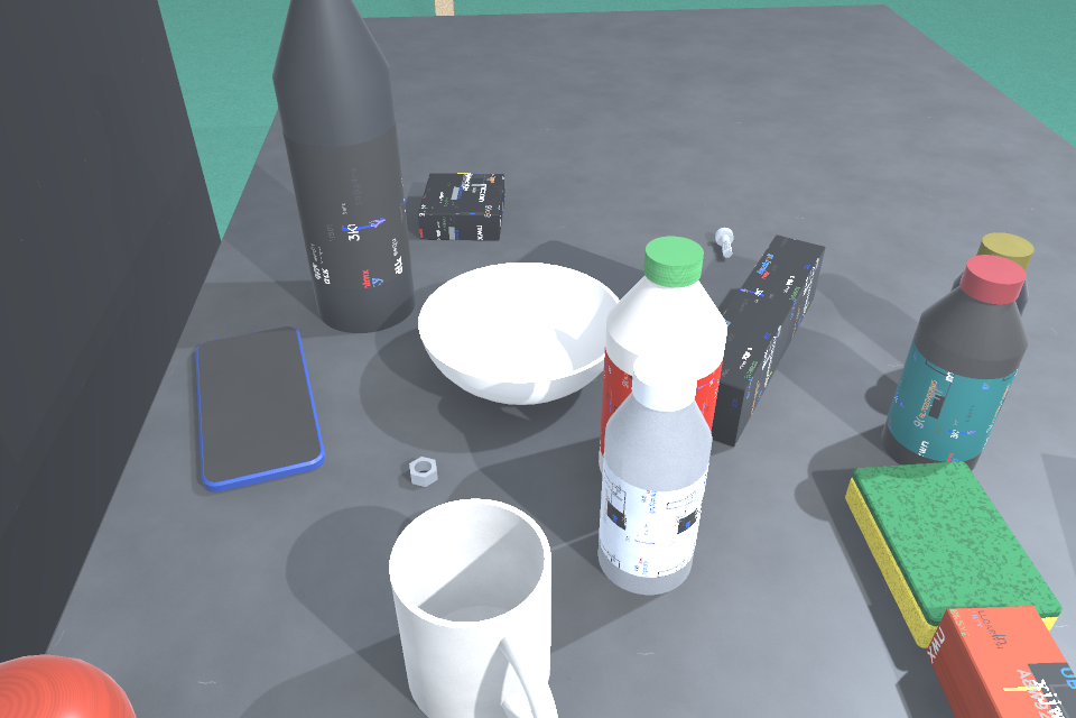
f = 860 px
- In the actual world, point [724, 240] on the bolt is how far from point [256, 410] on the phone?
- 40.7 cm.
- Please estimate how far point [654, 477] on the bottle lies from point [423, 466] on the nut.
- 17.9 cm.
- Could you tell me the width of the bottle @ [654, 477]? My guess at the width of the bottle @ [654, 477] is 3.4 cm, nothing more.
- 5 cm.
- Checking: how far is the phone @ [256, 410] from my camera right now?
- 57 cm.
